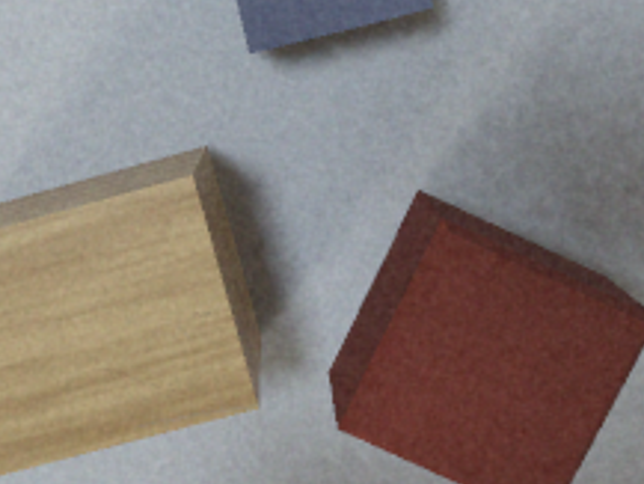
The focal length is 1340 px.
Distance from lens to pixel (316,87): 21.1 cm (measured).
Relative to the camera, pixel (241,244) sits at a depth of 21.5 cm.
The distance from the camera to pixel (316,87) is 21.1 cm.
